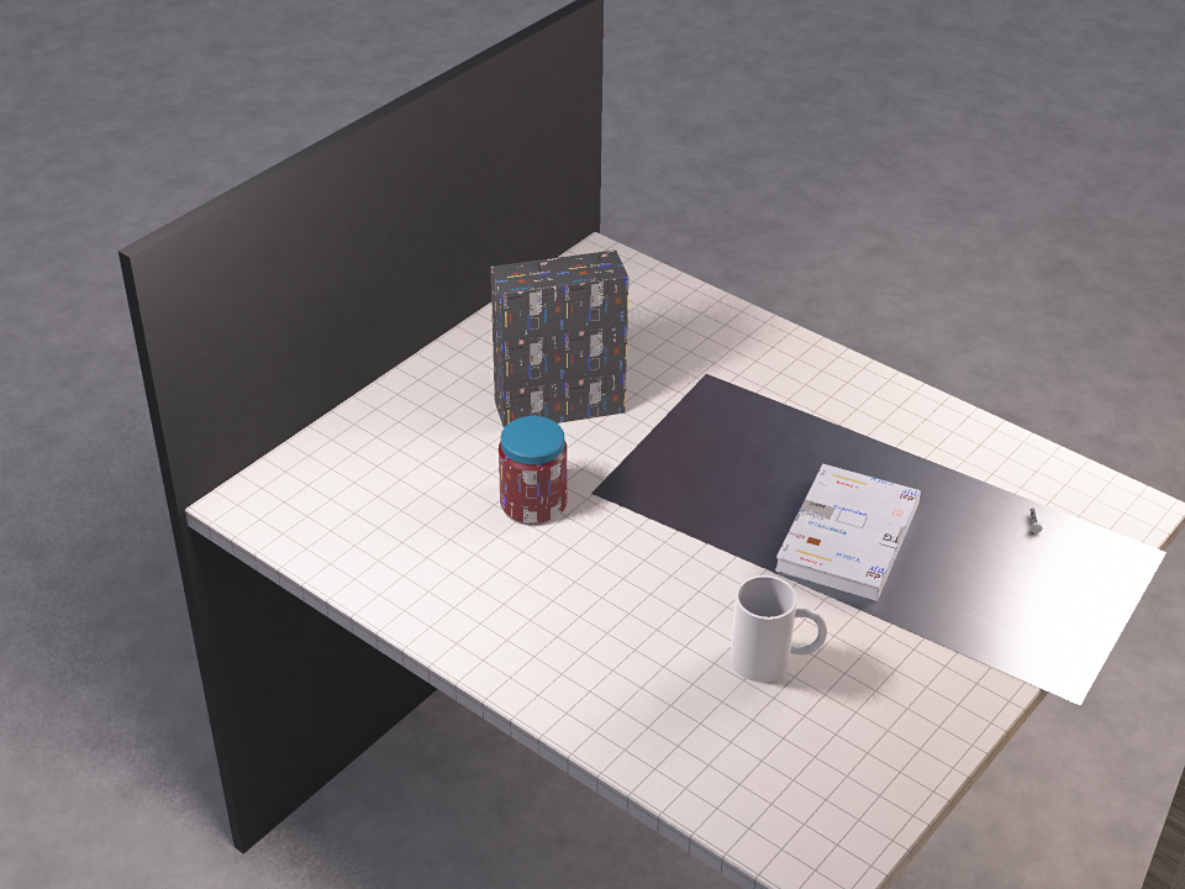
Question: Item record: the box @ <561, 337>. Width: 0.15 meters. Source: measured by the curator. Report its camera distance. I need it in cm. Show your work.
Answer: Real size ≈ 15.0 cm (your figure)
Endpoints: (492, 340), (626, 336)
Size in the image = √((626 − 492)² + (340 − 336)²) = 134 px
Focal length ≈ 1770 px
Distance from the camera = focal length × real size / size in the image = 1770 × 15.0 / 134 = 198.1 cm
